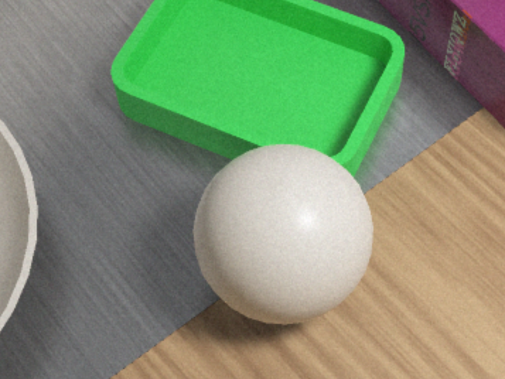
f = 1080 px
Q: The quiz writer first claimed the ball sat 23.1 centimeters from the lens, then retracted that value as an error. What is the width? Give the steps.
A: Depth ≈ 38.7 cm
Edges: (220, 296), (345, 171)
Size in pixels = √((345 − 220)² + (296 − 171)²) = 177 px
Real size = depth × size in pixels / focal length = 38.7 × 177 / 1080 = 6.3 cm
